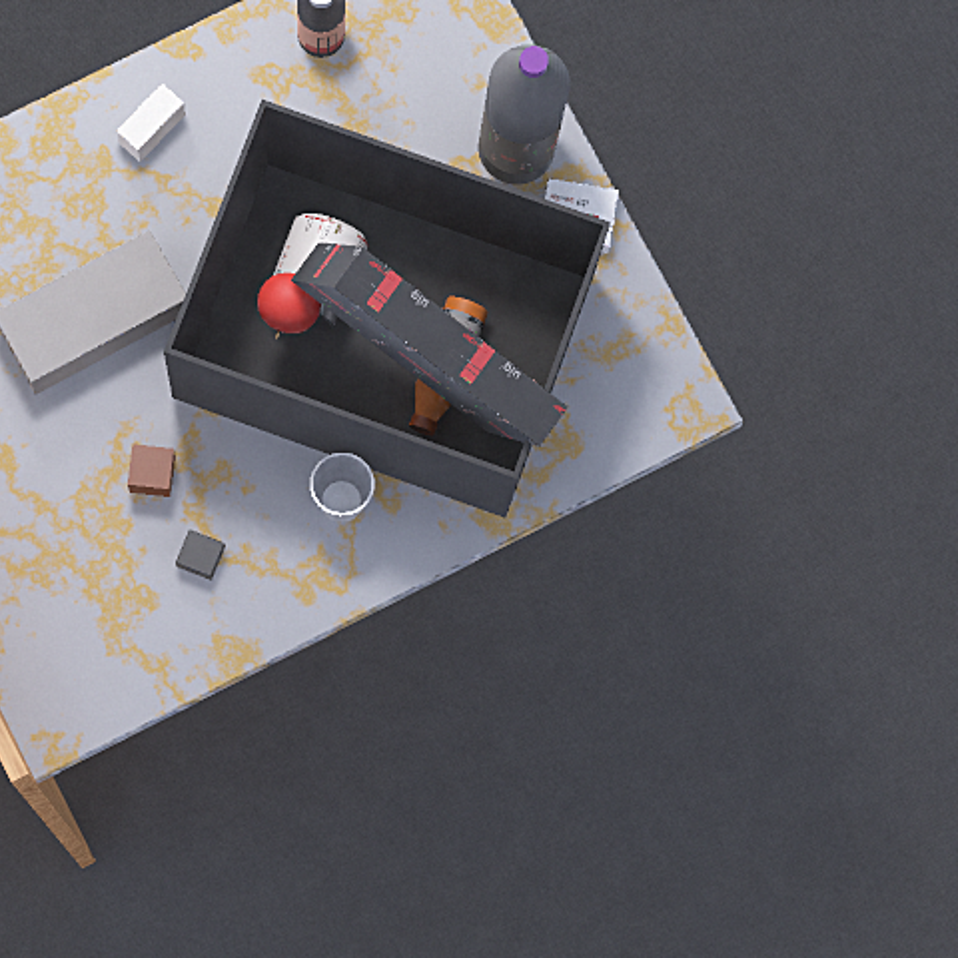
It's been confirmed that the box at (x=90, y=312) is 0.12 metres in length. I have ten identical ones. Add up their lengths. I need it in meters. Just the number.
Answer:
1.2
